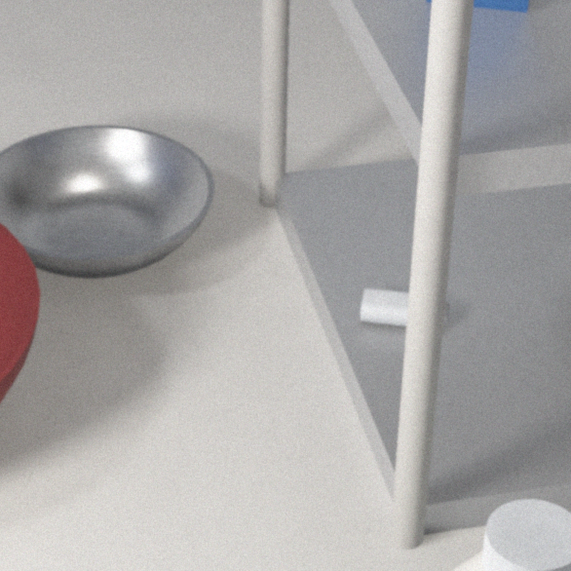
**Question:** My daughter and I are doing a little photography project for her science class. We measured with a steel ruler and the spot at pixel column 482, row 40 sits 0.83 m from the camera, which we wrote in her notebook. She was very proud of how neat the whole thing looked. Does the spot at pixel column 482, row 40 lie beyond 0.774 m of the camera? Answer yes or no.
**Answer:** Yes.

